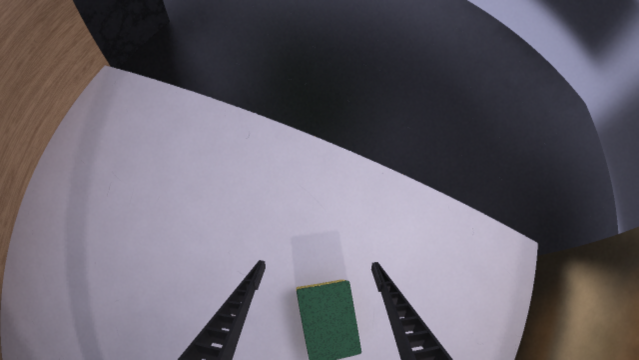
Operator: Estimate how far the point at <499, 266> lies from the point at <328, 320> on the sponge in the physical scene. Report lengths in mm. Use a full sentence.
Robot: Taking depth into account, the point at <328, 320> on the sponge and the point at <499, 266> are 306mm apart.
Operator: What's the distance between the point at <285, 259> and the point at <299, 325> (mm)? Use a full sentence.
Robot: A straight line from the point at <285, 259> to the point at <299, 325> would be 85mm long.
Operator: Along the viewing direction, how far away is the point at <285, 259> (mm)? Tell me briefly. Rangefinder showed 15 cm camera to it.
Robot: The depth of the point at <285, 259> is 150mm.
